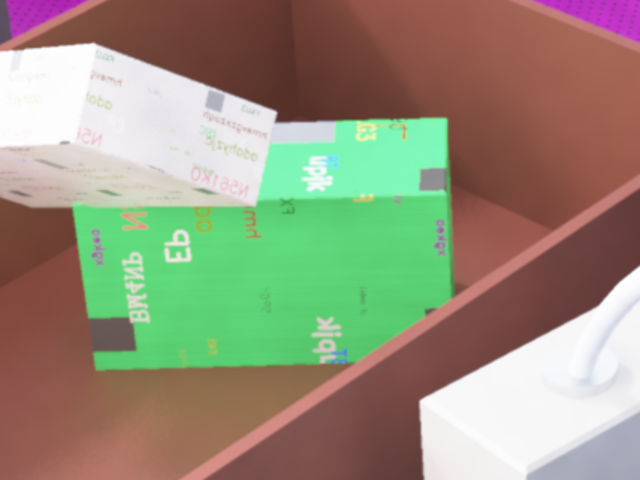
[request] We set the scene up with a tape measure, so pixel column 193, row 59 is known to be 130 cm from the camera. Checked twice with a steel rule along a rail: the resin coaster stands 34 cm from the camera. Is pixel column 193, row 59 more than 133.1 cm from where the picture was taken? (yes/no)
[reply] No
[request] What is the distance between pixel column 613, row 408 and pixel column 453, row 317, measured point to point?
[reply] 8.6 cm
